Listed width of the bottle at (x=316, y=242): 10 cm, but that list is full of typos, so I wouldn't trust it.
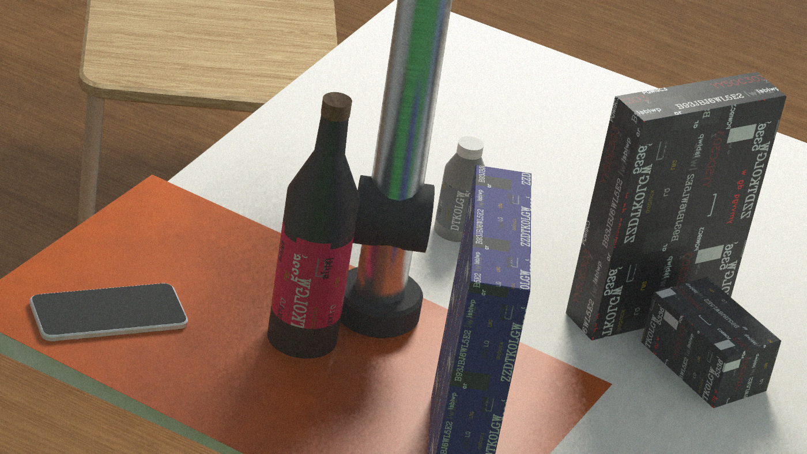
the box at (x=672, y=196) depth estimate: 243 cm.
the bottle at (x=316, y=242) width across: 7 cm.
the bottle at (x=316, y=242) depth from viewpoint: 231 cm.
